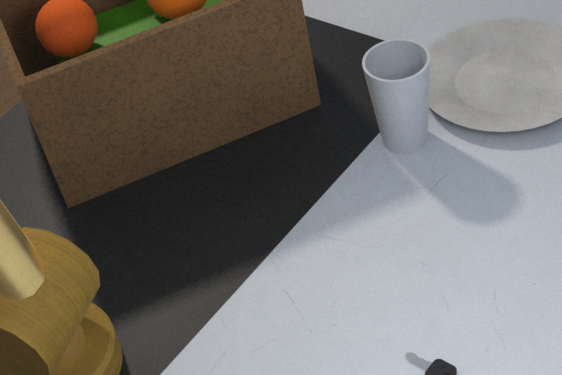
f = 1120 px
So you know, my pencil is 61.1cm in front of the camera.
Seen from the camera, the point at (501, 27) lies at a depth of 127.2cm.
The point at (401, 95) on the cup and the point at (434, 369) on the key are 28.1cm apart.
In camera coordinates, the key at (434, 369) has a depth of 97.2cm.
